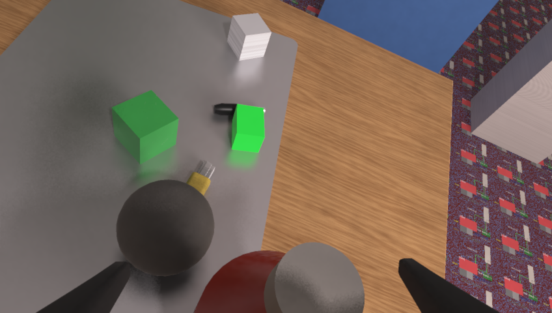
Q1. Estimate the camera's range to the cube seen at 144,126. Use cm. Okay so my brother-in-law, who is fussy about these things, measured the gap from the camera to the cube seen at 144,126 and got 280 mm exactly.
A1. 28 cm

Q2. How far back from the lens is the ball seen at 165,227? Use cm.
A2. 21.8 cm

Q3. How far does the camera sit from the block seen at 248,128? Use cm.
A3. 32 cm

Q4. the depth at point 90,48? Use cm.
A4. 35.1 cm

